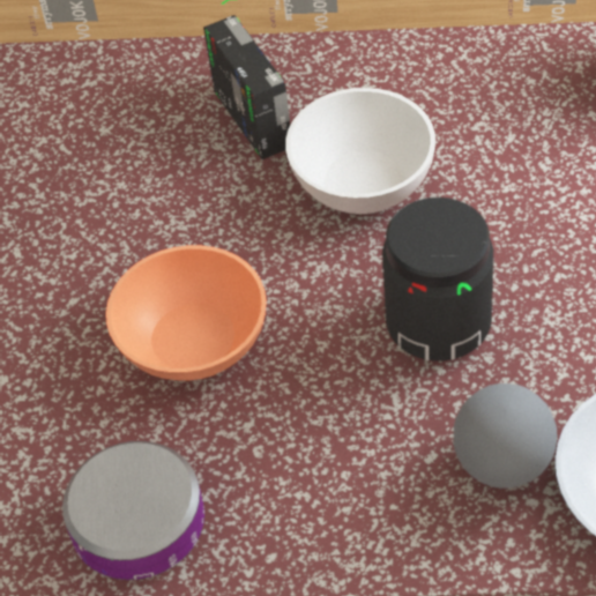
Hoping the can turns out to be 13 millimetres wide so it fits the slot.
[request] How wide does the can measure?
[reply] 84 millimetres
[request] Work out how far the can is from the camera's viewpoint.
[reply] 992 millimetres
